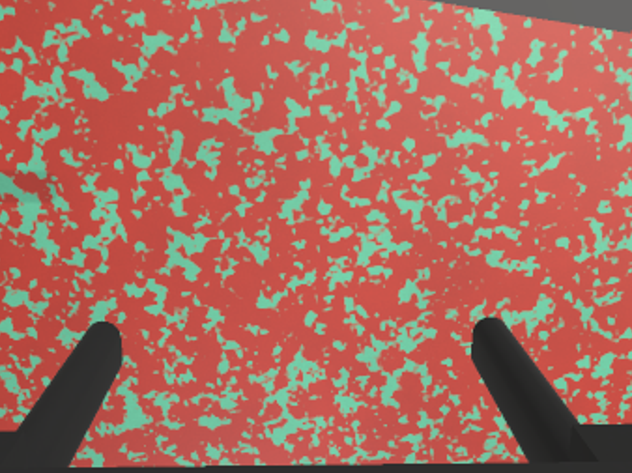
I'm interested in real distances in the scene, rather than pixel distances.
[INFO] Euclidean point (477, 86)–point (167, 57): 10 centimeters
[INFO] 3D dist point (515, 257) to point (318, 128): 8 centimeters
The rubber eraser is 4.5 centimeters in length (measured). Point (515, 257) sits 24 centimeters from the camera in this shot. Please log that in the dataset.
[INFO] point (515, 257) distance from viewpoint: 24 centimeters
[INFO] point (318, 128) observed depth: 22 centimeters
